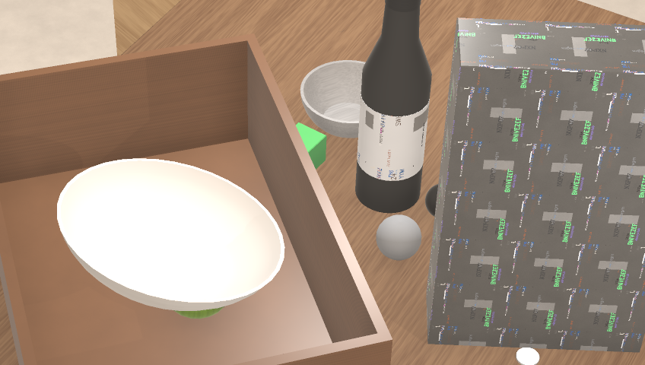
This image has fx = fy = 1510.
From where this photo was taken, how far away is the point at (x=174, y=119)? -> 54.7 inches
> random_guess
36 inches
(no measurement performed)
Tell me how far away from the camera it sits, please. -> 54.7 inches
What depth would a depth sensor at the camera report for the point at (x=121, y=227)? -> 48.1 inches
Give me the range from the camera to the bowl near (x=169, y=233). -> 48.6 inches
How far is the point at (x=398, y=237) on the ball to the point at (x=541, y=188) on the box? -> 7.8 inches
